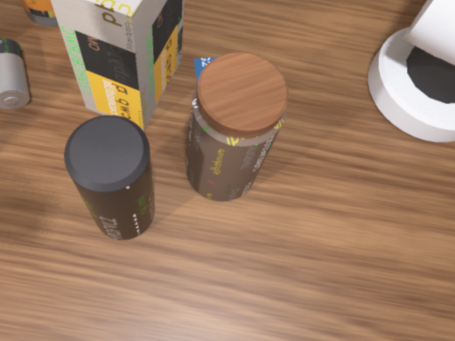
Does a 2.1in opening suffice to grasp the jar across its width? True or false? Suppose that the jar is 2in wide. true
